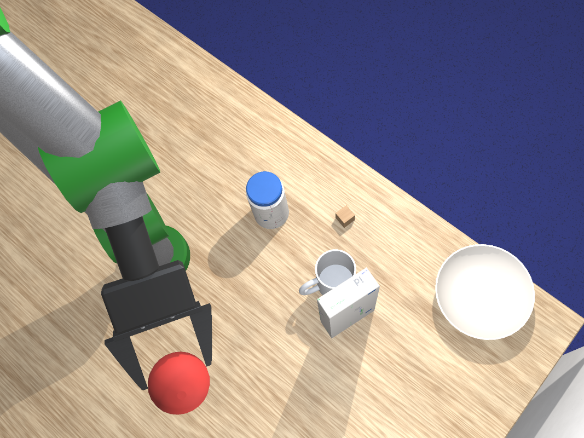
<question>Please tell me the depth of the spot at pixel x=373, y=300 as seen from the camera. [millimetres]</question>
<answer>approx. 1013 millimetres</answer>
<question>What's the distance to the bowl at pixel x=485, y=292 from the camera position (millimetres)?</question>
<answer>approx. 1104 millimetres</answer>
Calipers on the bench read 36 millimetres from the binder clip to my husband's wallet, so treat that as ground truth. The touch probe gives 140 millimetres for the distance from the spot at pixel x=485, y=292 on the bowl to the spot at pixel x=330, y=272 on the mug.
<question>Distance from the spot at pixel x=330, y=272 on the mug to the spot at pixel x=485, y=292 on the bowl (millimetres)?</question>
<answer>140 millimetres</answer>
